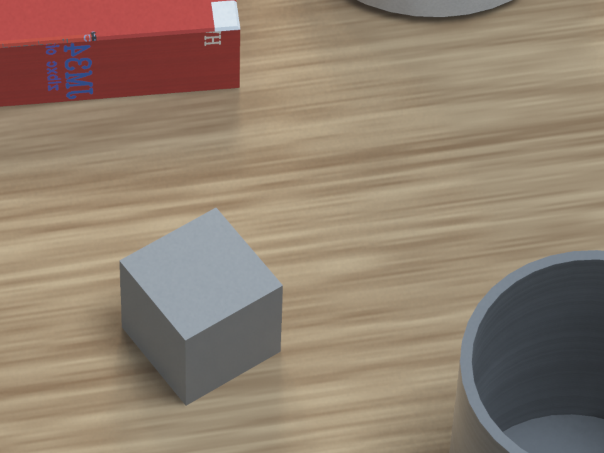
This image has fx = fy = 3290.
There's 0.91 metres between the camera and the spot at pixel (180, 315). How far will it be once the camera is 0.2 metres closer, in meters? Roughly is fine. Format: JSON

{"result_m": 0.71}

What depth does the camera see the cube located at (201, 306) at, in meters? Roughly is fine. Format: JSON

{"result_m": 0.91}

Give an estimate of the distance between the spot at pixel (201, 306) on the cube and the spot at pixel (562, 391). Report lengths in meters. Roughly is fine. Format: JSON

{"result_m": 0.1}

